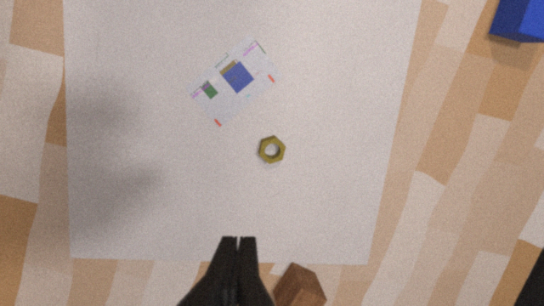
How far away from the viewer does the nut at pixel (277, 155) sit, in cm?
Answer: 40.6 centimeters
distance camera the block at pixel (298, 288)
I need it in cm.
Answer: 41.1 centimeters
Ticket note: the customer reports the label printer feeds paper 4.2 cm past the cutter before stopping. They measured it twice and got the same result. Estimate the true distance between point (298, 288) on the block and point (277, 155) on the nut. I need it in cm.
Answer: 14.7 centimeters
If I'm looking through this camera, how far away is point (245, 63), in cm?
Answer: 38.3 centimeters
